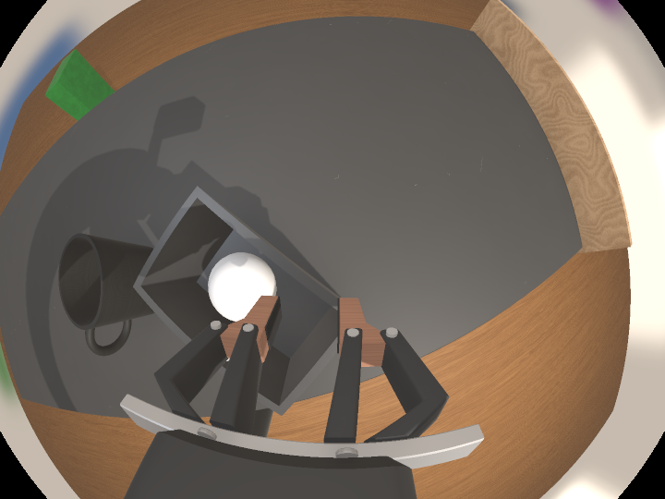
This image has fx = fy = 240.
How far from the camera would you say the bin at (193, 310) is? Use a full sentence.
Measured from the camera, the bin at (193, 310) is 15.1 centimeters away.
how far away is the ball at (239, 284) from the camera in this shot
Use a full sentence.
The scene depth at the ball at (239, 284) is 15.4 centimeters.
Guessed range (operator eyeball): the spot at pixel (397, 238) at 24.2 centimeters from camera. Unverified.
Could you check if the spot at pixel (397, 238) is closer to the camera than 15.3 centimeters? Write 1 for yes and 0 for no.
0
